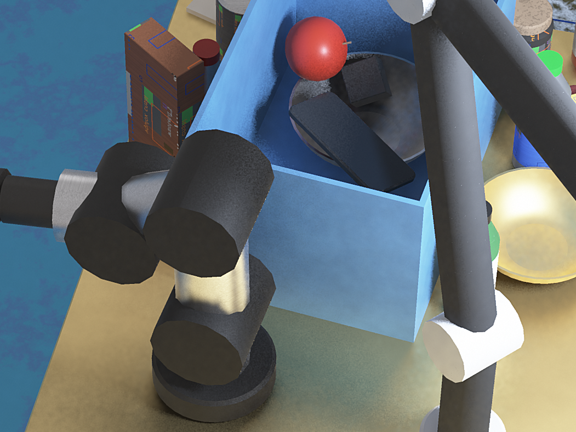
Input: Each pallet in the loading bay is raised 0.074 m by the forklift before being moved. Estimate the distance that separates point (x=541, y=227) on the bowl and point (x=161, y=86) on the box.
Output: 0.45 m.
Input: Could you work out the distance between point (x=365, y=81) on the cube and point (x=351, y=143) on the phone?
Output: 0.11 m.
